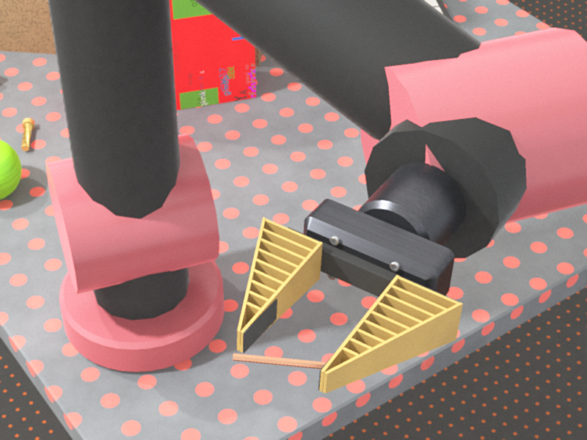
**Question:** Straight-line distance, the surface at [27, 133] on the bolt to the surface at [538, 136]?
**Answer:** approx. 69.4 centimetres

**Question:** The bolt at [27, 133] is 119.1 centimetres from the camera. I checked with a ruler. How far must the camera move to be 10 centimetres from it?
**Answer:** 109.1 centimetres

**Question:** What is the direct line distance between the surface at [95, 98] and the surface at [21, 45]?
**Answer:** approx. 55.3 centimetres

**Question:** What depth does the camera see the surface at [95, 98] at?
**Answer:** approx. 80.1 centimetres

